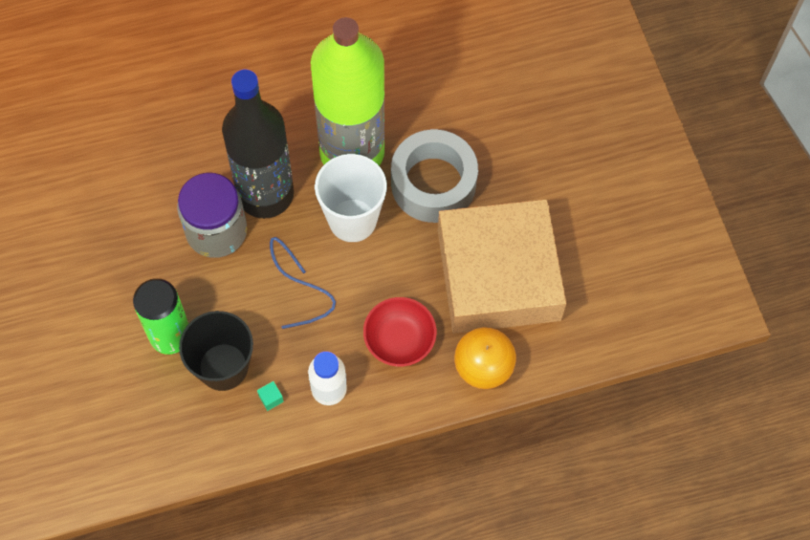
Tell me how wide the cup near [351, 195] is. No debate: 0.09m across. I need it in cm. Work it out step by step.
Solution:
Physical span = 9.0 cm (as stated)
So the width is 9.0 cm.
